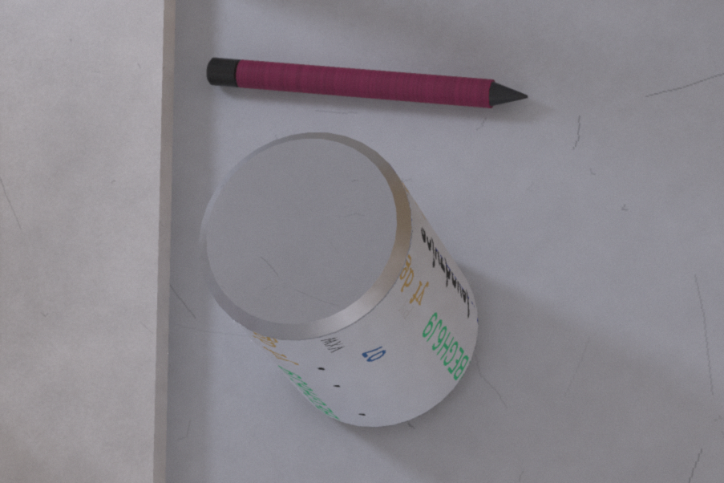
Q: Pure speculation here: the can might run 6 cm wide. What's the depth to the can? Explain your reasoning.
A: Physical size ≈ 7.3 cm
Endpoints: (264, 353), (419, 207)
Apparent size = √((419 - 264)² + (353 - 207)²) = 213 px
Focal length ≈ 2610 px
Distance from the camera = focal length · physical size / apparent size = 2610 · 7.3 / 213 = 89.5 cm
